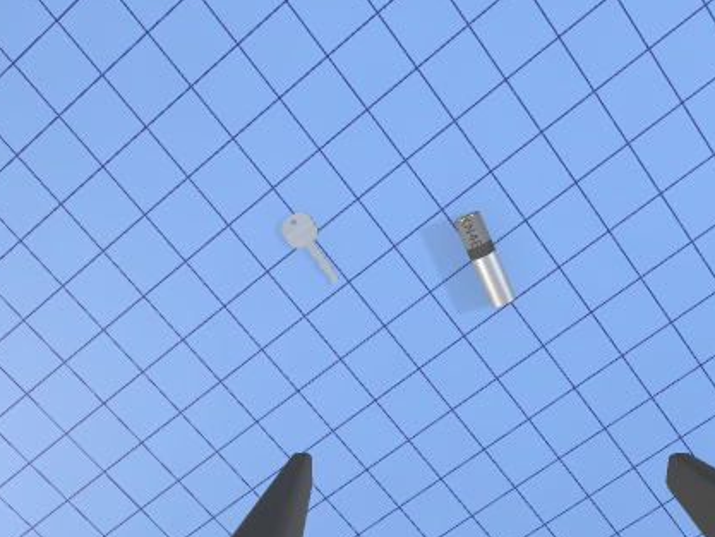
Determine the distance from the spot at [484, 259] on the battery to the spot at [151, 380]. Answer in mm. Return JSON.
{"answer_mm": 260}
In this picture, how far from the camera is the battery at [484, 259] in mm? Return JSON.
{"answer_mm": 392}
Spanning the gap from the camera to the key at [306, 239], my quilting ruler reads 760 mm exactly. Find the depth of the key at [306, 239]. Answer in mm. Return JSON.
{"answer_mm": 760}
